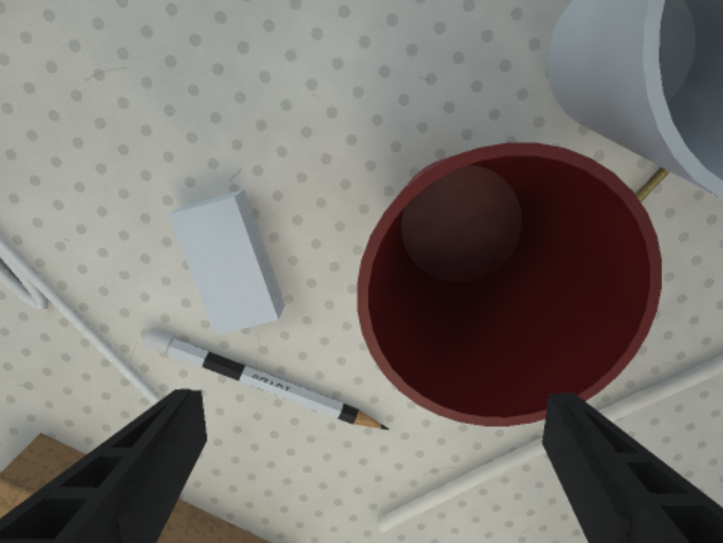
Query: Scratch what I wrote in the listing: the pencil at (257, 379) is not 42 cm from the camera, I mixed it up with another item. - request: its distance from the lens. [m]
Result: approx. 0.224 metres
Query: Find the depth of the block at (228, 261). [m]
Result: approx. 0.198 metres
